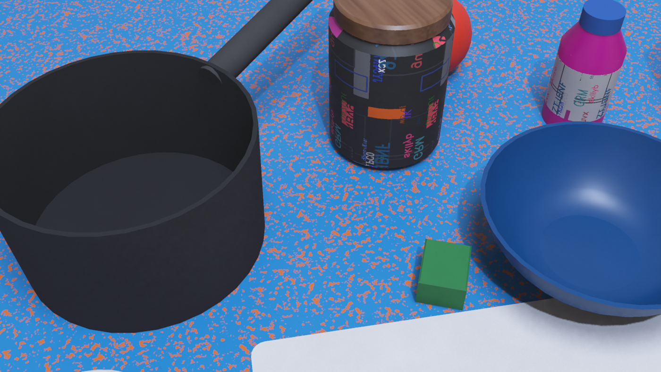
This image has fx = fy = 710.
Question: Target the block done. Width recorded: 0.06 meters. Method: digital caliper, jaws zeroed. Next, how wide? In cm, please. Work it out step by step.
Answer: Actual size = 6.0 cm (your figure)
Answer: 6.0 cm
